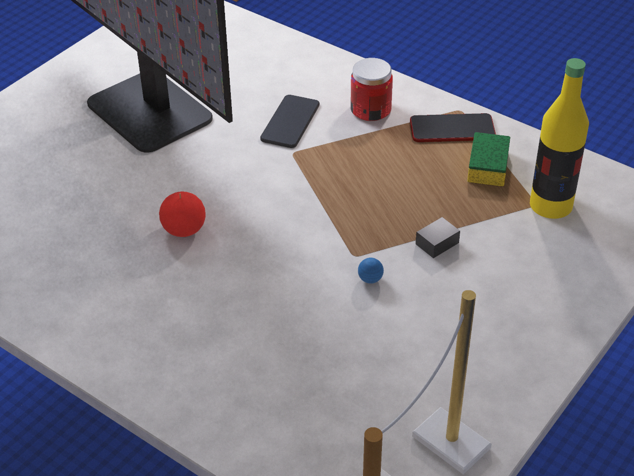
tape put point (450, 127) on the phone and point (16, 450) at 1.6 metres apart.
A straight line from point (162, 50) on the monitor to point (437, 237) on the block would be 0.82 metres long.
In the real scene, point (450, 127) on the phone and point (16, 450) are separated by 1.6 metres, point to point.
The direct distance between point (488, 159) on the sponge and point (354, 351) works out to 0.67 metres.
